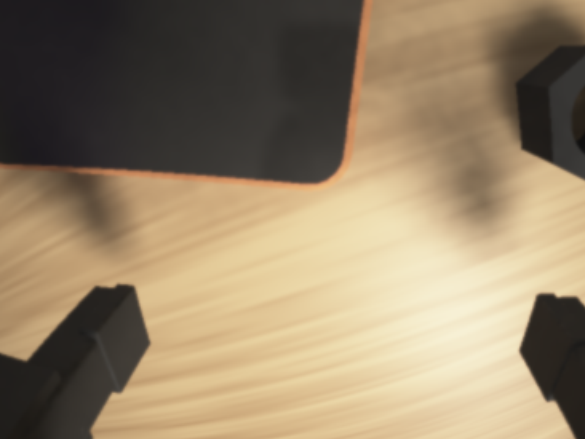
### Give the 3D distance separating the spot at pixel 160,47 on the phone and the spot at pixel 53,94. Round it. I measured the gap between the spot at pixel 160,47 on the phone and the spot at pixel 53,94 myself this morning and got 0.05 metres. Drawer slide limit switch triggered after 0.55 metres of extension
0.05 metres.

